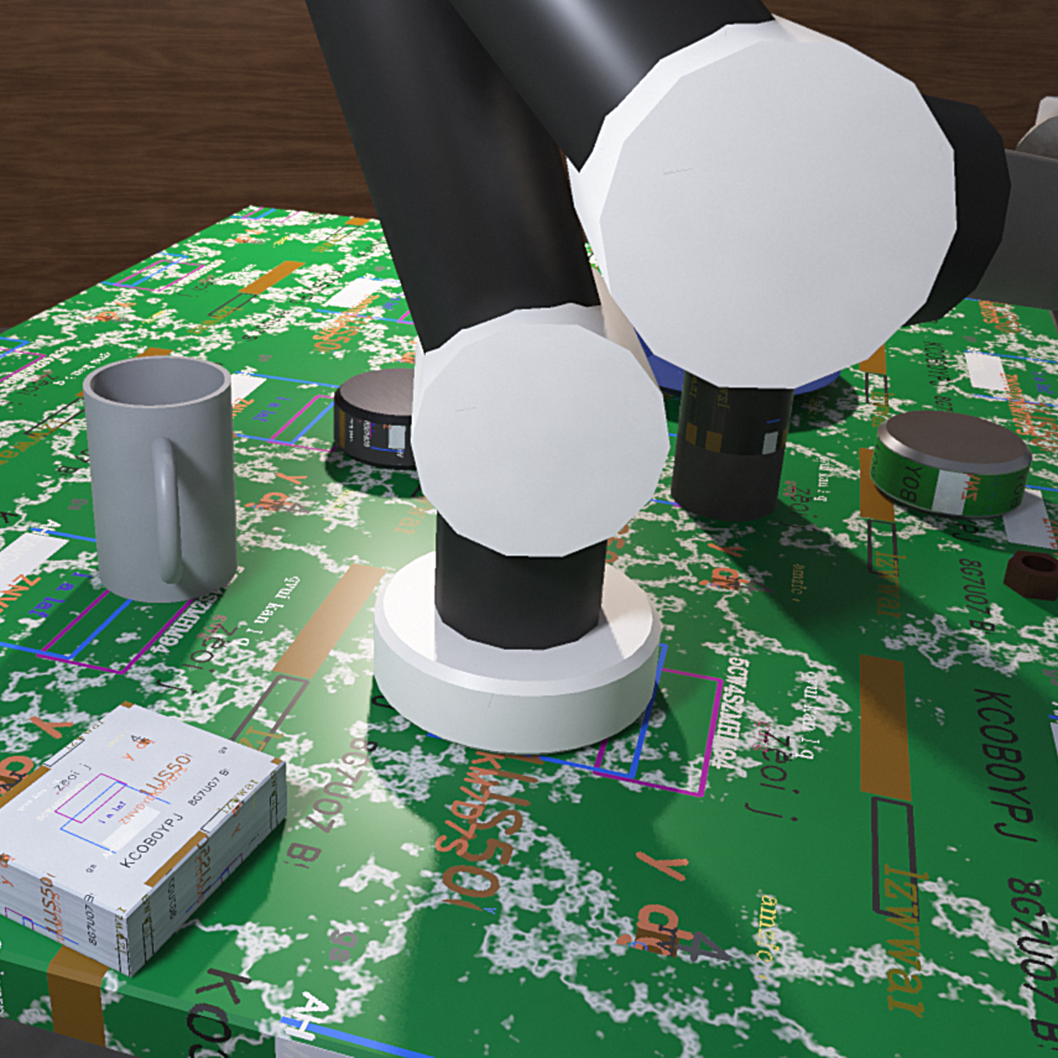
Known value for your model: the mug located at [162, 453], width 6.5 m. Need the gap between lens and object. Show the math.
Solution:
6.5 m can't be right, so I'll go by the picture.
Real size ≈ 6.5 cm
Edges: (91, 483), (234, 474)
Apparent size = √((234 − 91)² + (483 − 474)²) = 143 px
Focal length ≈ 1280 px
Depth = focal length × real size ÷ apparent size = 1280 × 6.5 ÷ 143 = 58.2 cm
